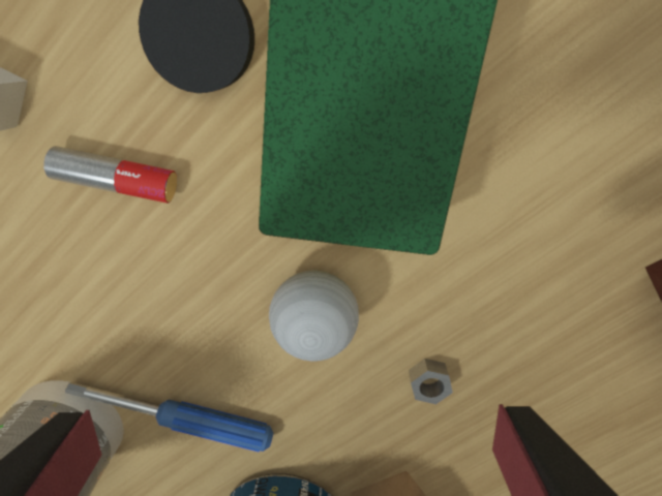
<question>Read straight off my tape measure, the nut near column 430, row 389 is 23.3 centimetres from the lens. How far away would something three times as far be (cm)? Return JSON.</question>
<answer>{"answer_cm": 69.9}</answer>
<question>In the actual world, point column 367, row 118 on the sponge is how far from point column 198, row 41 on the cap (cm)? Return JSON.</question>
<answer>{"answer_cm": 7.1}</answer>
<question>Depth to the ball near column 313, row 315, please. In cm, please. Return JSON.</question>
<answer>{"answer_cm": 17.9}</answer>
